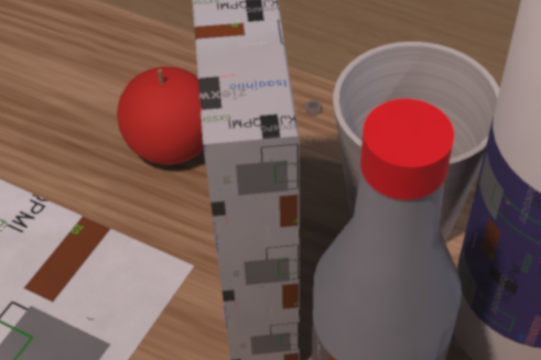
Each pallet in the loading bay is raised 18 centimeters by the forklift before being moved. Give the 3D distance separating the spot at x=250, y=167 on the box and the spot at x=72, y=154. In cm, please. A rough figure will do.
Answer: Approx. 27 centimeters
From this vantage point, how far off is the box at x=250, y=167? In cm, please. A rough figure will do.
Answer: Approx. 38 centimeters
